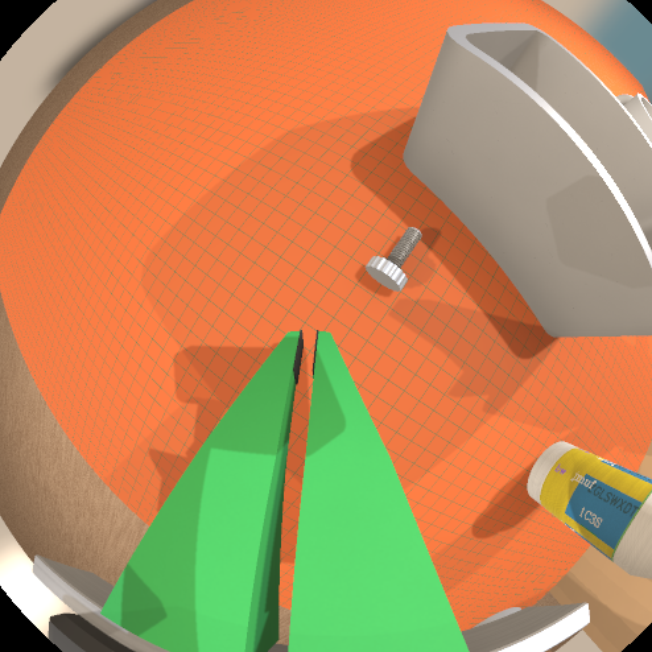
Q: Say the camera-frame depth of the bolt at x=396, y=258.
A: Roughly 0.113 m.
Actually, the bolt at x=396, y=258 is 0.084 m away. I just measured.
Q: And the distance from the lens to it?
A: It's 0.084 m.
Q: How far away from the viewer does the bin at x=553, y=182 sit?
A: The depth is 0.044 m.
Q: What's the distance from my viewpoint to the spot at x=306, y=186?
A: That's 0.096 m.
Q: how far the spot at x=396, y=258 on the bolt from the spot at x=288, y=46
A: I get 0.161 m.
